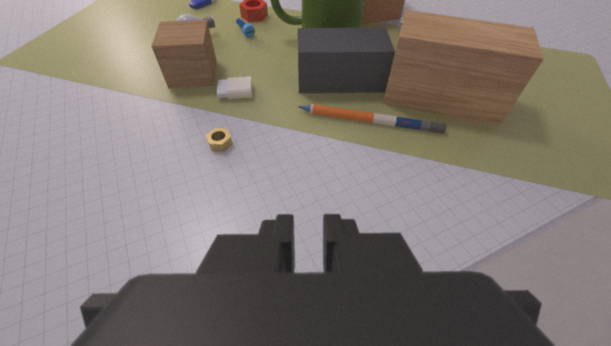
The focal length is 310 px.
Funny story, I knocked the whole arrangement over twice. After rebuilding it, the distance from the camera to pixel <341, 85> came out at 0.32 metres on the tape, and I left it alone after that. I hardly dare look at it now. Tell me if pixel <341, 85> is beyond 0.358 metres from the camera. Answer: No.
